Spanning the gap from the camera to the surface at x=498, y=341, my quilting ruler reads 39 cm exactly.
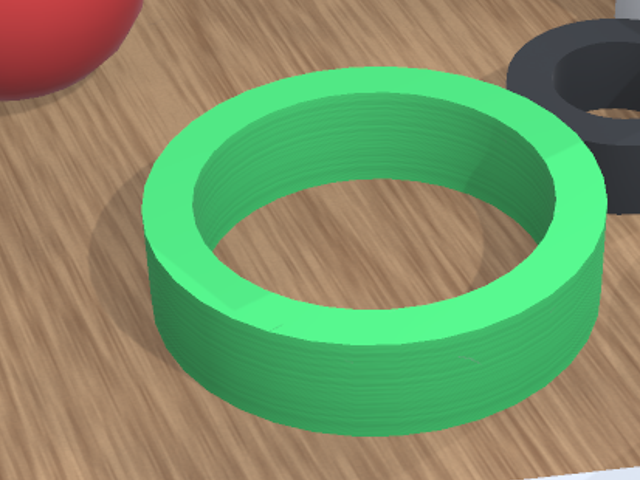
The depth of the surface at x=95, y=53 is 47.5 cm.
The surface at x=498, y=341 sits 39 cm from the camera.
